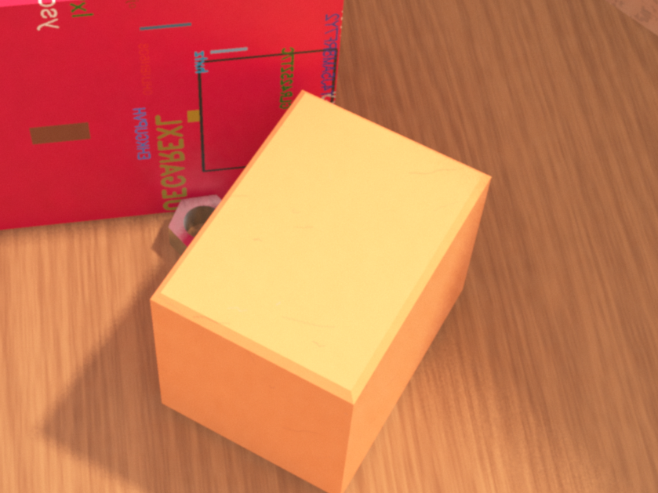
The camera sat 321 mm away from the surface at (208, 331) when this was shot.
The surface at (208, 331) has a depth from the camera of 321 mm.
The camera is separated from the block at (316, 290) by 325 mm.
